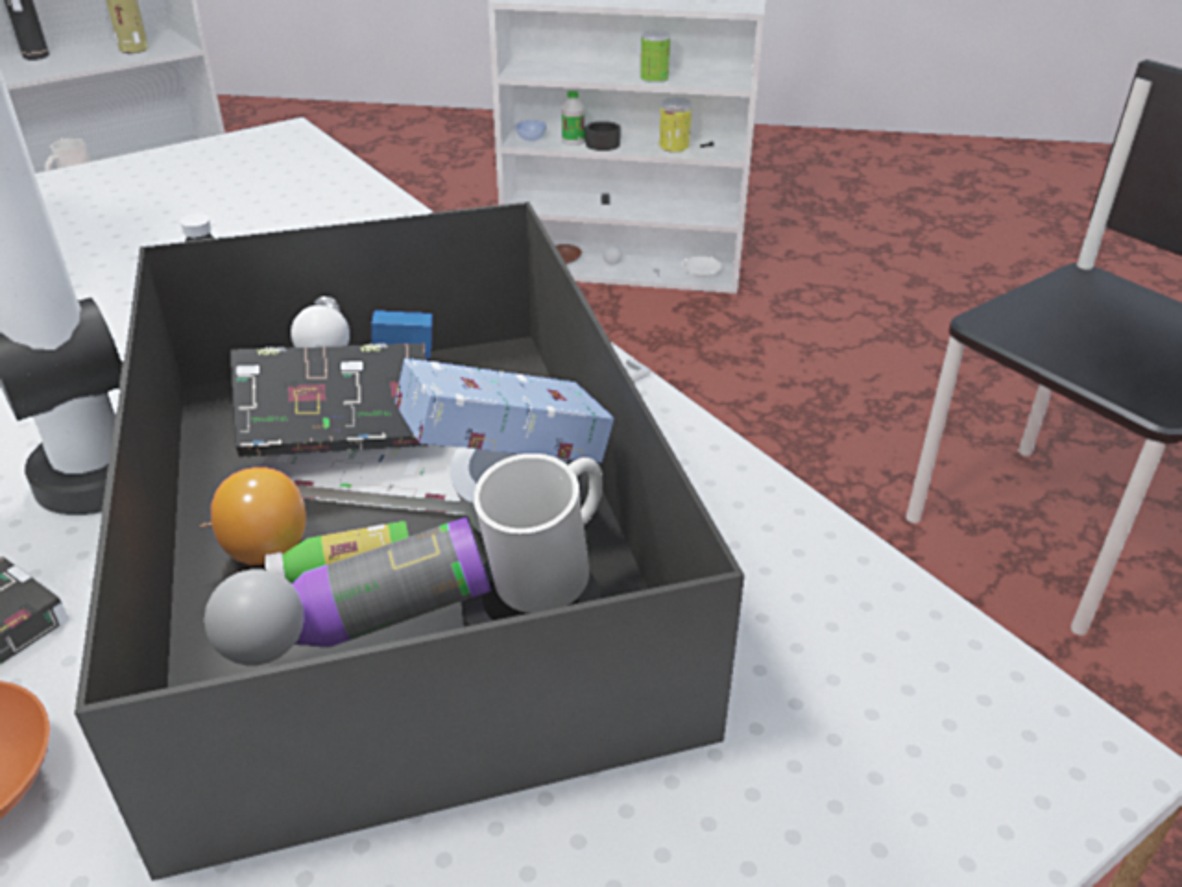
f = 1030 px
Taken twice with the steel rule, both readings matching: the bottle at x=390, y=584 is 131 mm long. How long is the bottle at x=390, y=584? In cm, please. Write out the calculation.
Actual size = 13.1 cm (as stated)
No estimate is needed, so the answer is 13.1 cm.
